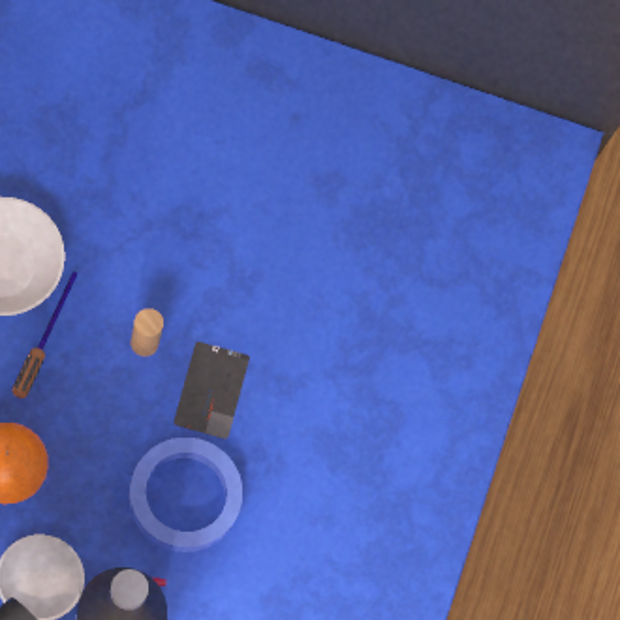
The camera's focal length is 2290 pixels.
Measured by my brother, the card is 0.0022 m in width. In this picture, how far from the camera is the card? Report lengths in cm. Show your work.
0.0022 m can't be right, so I'll go by the picture.
Real size ≈ 5.2 cm
Edge pixels: (184, 382), (236, 397)
Apparent size = sqrt((236 - 184)^2 + (397 - 382)^2) = 54 px
Distance = focal length * real size / apparent size = 2290 * 5.2 / 54 = 220.5 cm
